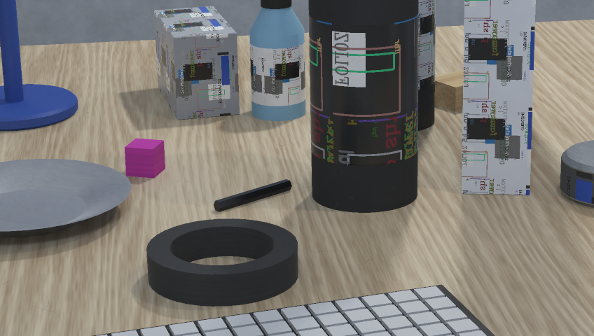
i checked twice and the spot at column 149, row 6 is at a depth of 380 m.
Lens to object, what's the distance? It looks closer to 382.1 centimeters, so I'd double-check that 380 m.
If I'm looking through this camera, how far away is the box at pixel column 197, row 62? 147.2 centimeters
